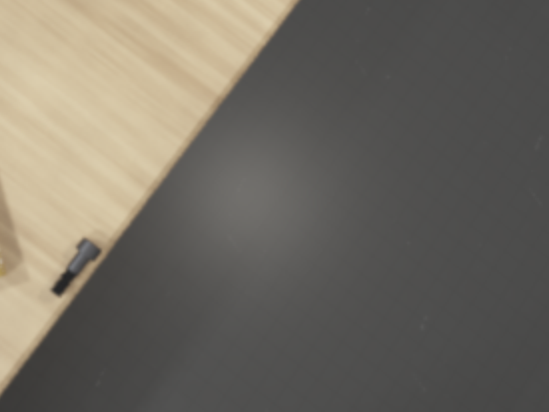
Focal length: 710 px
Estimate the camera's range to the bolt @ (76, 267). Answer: 0.26 metres
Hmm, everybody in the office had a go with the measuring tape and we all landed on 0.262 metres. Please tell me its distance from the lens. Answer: 0.262 metres
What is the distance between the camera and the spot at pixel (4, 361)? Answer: 0.262 metres
